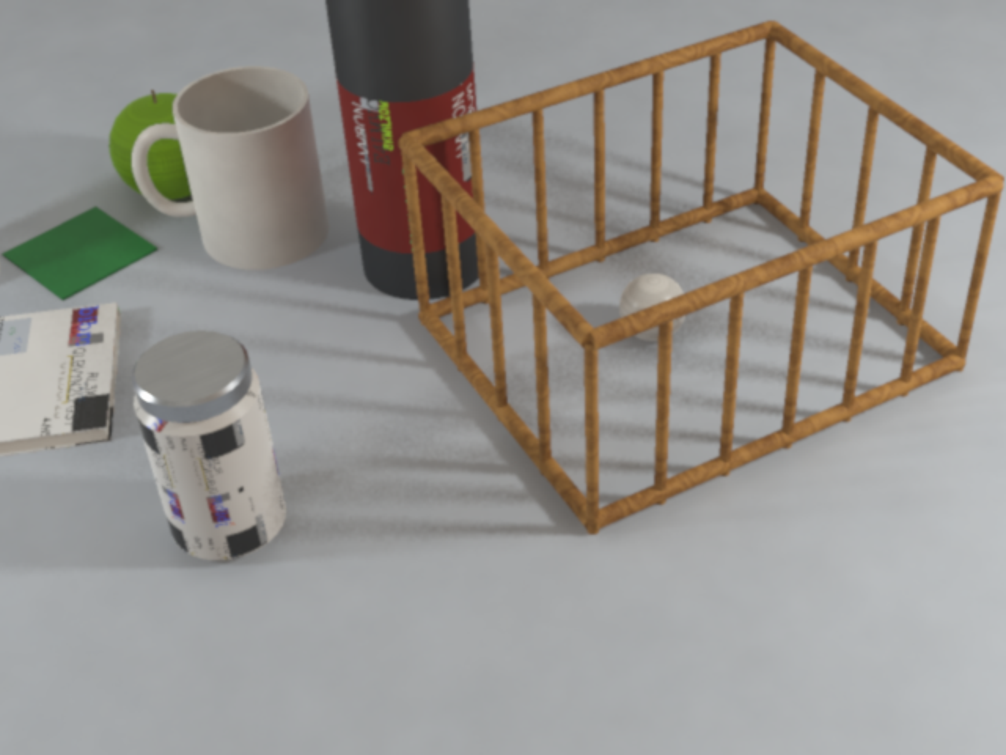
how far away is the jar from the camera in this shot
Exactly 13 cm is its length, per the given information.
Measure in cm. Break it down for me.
Physical span = 13.0 cm, as given
Edge pixels: (181, 334), (237, 557)
Apparent span = sqrt((237 - 181)**2 + (557 - 334)**2) = 230 px
Focal length ~ 1440 px
Depth = focal length * physical span / apparent span = 1440 * 13.0 / 230 = 81.4 cm
